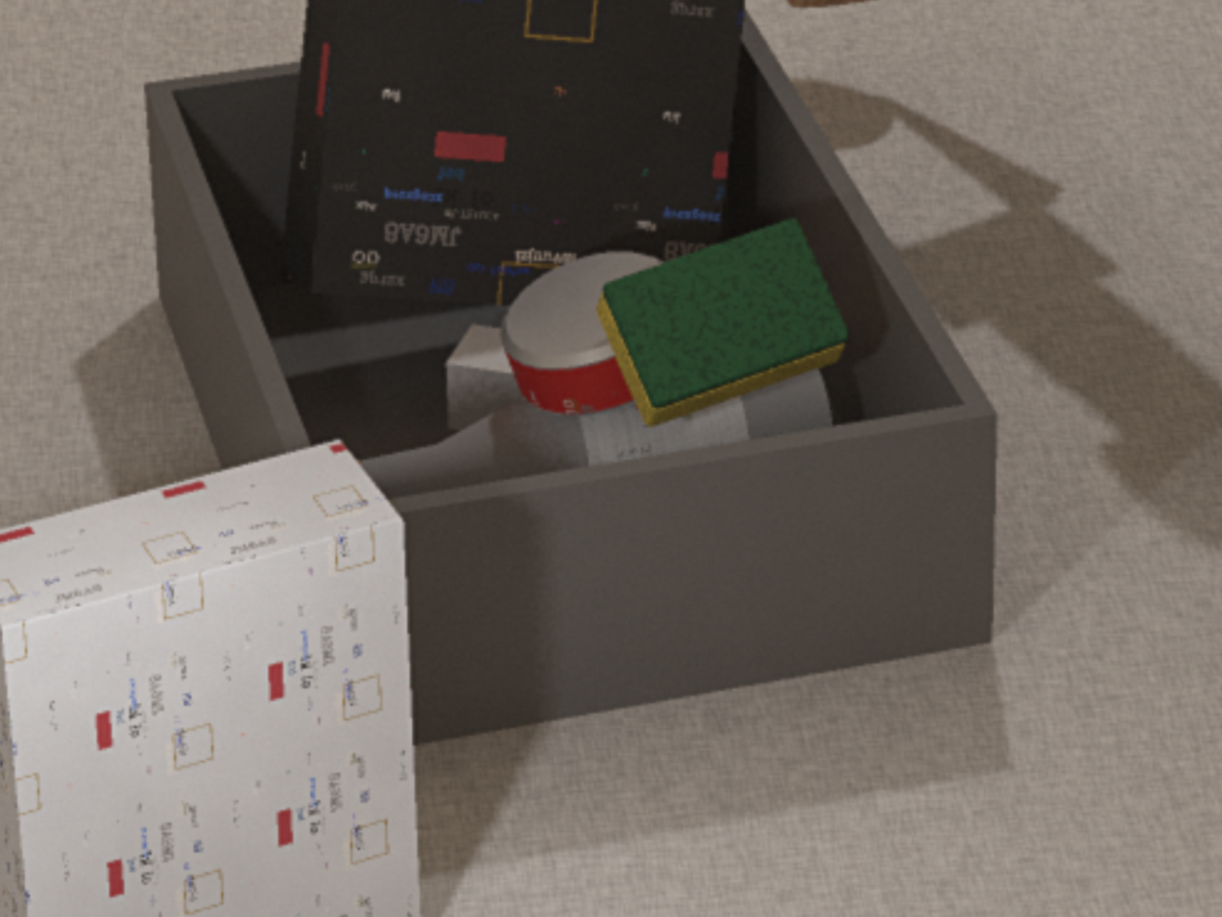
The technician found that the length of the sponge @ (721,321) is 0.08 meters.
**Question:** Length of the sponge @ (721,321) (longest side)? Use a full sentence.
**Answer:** The longest visible dimension of the sponge @ (721,321) is 0.08 meters.

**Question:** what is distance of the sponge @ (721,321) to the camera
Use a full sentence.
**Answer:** Along the camera's viewing axis, the sponge @ (721,321) is 1.75 meters out.

